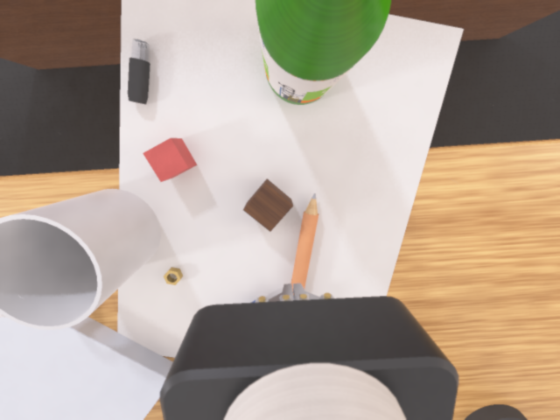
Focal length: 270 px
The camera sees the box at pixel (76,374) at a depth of 295 mm.
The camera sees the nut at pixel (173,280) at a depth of 288 mm.
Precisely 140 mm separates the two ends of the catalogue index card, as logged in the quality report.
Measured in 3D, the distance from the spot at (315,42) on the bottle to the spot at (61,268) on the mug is 282 mm.
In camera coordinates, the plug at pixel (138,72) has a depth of 230 mm.
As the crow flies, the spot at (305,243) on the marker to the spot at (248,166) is 96 mm.
